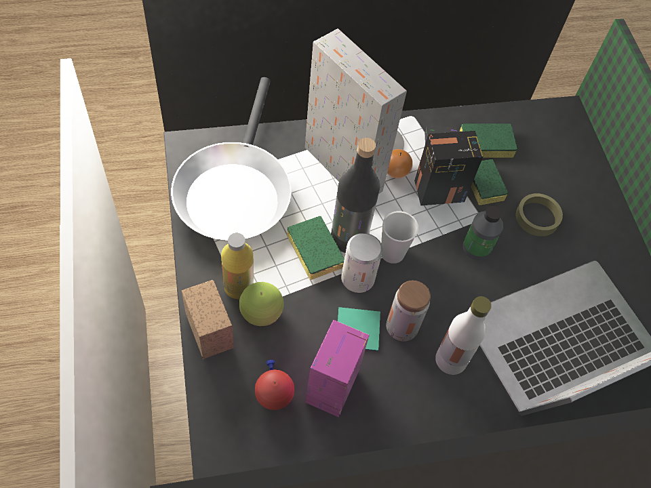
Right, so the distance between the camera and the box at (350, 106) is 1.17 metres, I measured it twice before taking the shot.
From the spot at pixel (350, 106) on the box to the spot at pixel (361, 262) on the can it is 0.24 metres.
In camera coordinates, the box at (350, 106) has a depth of 1.17 metres.
